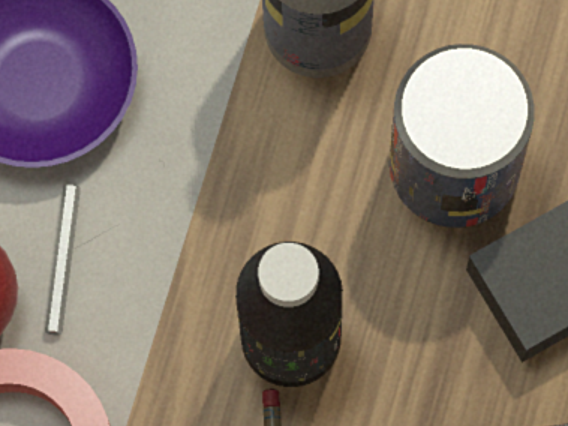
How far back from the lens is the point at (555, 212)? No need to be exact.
1.5 metres.

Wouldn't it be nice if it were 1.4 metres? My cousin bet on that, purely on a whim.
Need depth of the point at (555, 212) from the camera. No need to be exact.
1.5 metres.

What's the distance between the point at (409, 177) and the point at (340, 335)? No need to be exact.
0.1 metres.

